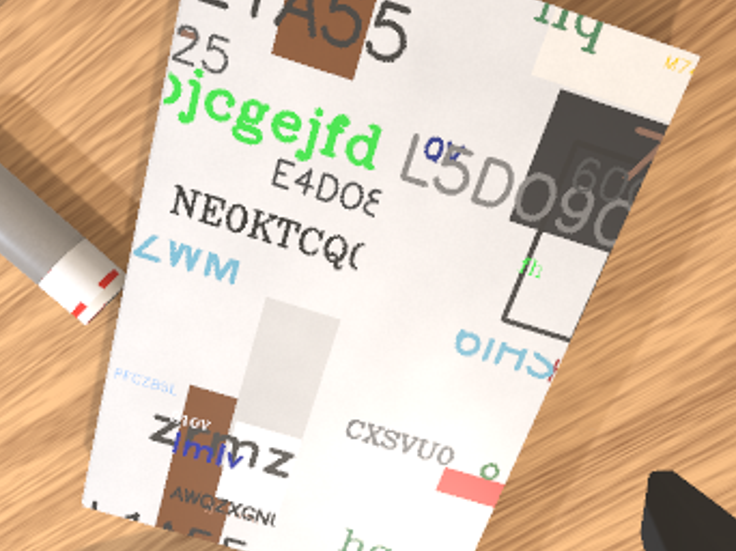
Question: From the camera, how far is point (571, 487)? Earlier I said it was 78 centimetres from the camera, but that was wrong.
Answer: 23.5 centimetres.

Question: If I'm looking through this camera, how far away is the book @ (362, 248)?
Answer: 19.5 centimetres.

